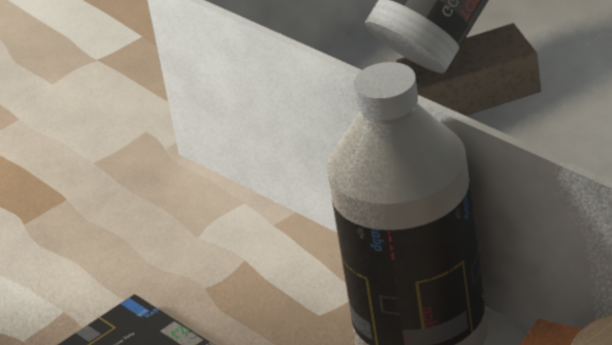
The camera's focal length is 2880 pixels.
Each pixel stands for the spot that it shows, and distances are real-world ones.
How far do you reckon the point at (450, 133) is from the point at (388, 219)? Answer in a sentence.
Between the point at (450, 133) and the point at (388, 219), the distance is 0.06 m.

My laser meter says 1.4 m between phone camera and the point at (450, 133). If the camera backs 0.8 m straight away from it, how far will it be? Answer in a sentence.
It works out to 2.2 m.

